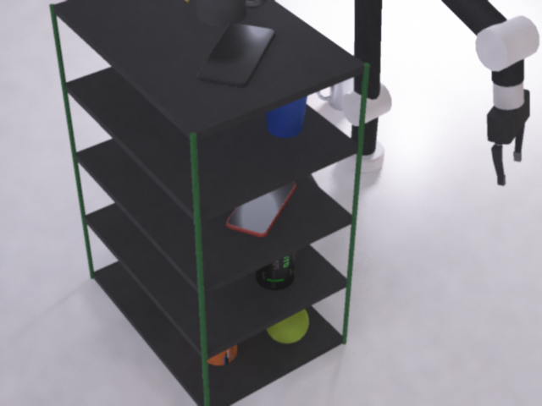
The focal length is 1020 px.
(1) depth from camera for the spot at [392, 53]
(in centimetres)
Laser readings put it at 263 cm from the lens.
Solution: 263
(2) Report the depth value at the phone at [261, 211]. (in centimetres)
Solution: 167
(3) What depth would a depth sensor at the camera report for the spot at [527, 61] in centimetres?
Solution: 261
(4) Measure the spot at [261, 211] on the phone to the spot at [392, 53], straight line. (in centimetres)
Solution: 110
